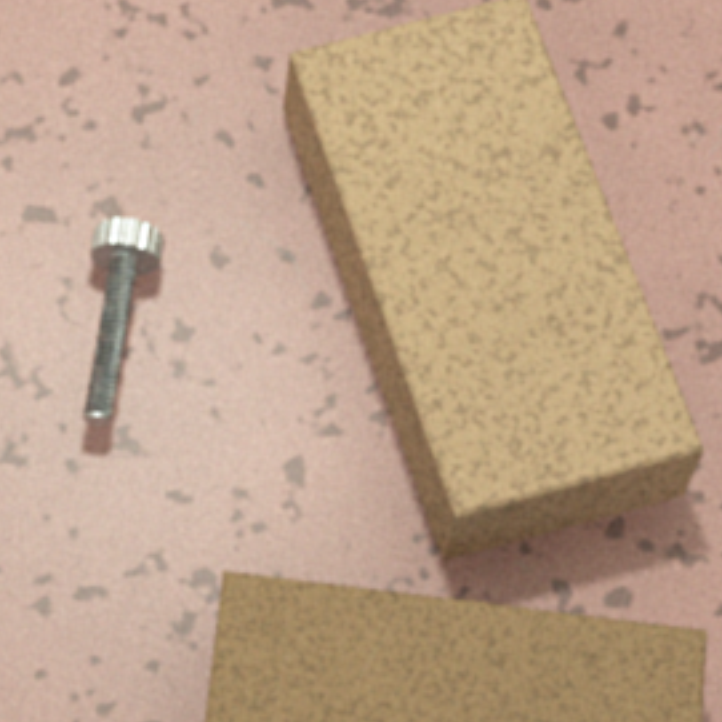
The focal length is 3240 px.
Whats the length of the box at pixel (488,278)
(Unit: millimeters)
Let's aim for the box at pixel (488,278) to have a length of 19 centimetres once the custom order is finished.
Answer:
106 millimeters.
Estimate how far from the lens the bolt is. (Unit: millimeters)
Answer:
638 millimeters.
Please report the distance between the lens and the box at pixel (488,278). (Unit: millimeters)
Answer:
620 millimeters.
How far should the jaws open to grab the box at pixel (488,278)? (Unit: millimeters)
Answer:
53 millimeters.
